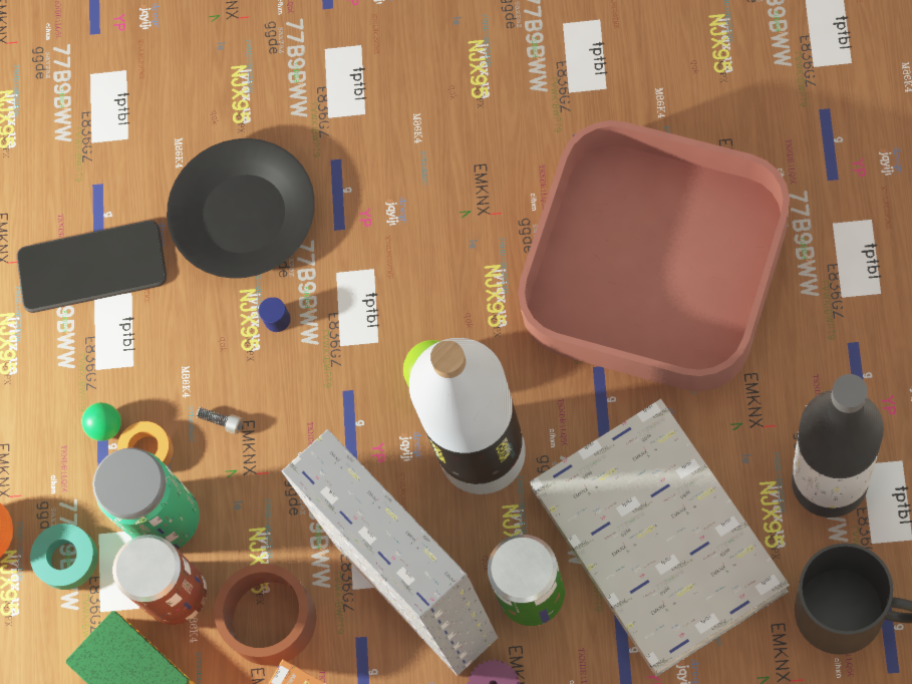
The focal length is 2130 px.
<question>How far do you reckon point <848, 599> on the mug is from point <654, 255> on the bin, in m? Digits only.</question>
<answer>0.41</answer>
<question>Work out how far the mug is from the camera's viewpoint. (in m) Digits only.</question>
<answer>2.08</answer>
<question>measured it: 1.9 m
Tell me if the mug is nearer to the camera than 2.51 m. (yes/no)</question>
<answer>Yes</answer>
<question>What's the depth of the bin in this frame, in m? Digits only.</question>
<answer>2.01</answer>
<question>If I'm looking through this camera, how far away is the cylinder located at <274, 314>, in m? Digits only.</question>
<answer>2</answer>
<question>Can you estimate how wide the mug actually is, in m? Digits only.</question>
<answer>0.09</answer>
